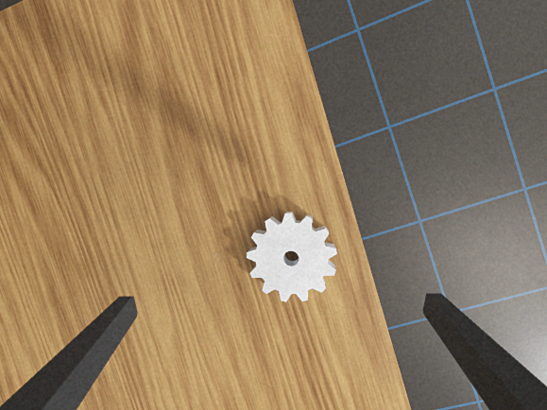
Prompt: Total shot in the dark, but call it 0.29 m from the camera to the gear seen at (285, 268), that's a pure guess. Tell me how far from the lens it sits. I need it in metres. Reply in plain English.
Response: 0.16 m, roughly.

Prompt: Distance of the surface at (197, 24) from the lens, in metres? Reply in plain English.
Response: Around 0.16 m.

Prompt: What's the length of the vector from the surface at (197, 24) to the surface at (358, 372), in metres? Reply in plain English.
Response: Approximately 0.22 m.

